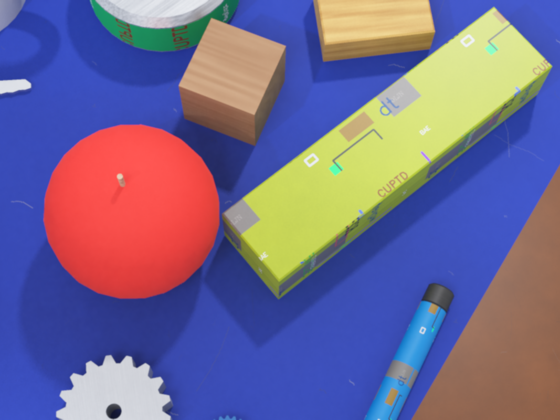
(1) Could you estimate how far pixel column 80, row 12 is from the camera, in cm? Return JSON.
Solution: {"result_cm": 61.8}
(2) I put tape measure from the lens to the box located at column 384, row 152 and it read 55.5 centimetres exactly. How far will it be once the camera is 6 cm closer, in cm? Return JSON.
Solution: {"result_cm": 49.5}
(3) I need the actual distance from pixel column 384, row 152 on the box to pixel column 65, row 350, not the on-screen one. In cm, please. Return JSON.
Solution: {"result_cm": 18.6}
